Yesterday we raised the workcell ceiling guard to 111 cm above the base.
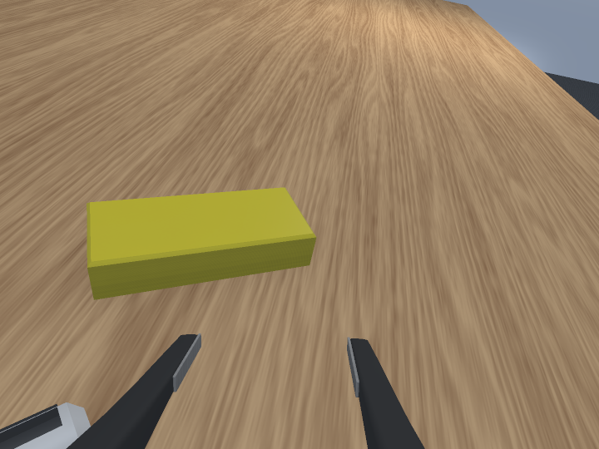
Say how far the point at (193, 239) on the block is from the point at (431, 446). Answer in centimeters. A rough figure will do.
11 cm.
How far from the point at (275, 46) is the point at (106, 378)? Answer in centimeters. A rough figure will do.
41 cm.
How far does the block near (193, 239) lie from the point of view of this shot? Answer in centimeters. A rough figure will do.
15 cm.
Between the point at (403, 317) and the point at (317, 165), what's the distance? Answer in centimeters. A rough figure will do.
12 cm.
